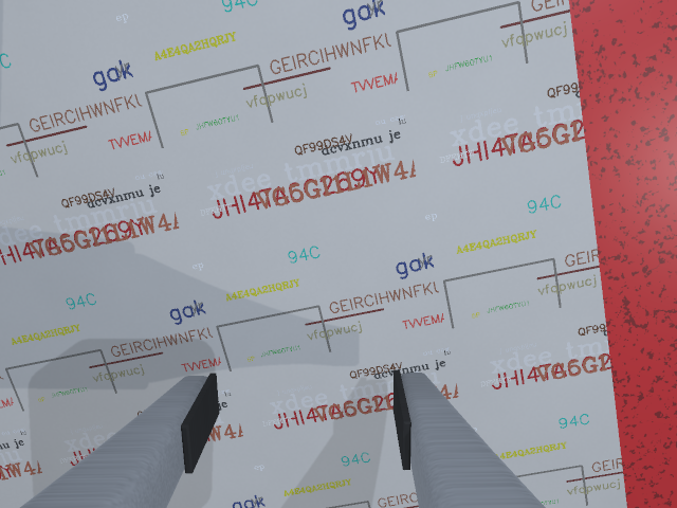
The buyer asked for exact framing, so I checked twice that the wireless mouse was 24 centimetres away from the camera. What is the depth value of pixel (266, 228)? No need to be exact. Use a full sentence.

The depth of pixel (266, 228) is 13 centimetres.

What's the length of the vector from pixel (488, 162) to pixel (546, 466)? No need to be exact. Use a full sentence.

A straight line from pixel (488, 162) to pixel (546, 466) would be 9 centimetres long.

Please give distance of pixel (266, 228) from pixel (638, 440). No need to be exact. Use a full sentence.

Taking depth into account, pixel (266, 228) and pixel (638, 440) are 12 centimetres apart.

